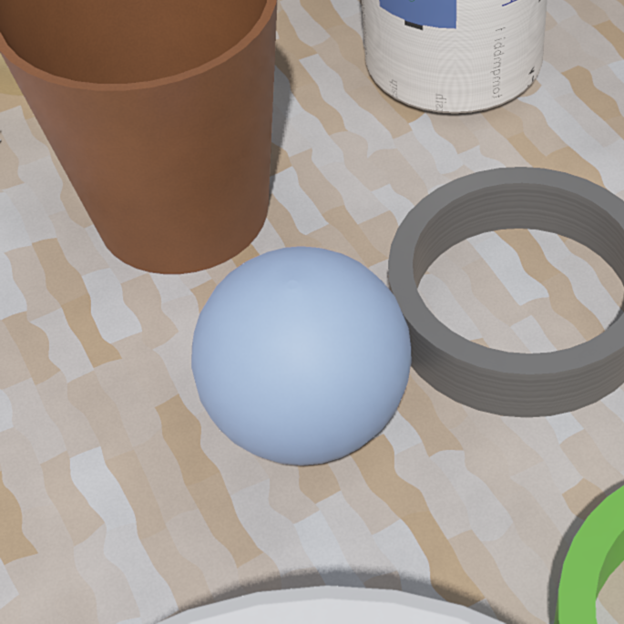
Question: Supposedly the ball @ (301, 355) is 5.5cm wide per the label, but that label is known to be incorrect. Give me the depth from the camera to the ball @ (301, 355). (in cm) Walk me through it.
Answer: Actual size ~ 6.4 cm
Edge pixels: (191, 355), (410, 355)
Size in pixels = 410 - 191 = 219 px
Focal length ~ 1270 px
Distance from the camera = focal length * actual size / size in pixels = 1270 * 6.4 / 219 = 37.1 cm
